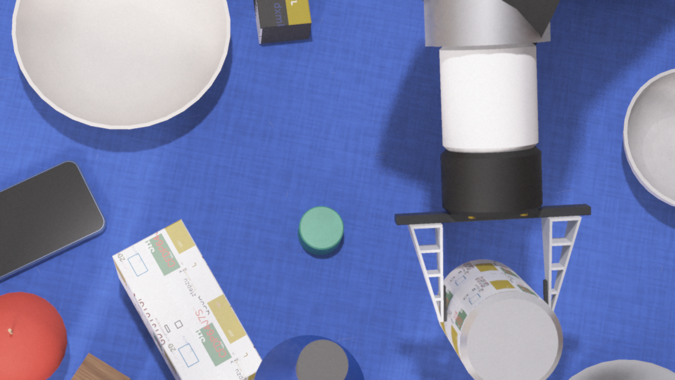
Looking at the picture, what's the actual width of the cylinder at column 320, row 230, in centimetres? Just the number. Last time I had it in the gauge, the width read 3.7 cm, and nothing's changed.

3.7

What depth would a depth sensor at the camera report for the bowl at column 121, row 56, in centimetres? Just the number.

116.4

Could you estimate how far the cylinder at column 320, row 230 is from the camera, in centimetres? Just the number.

112

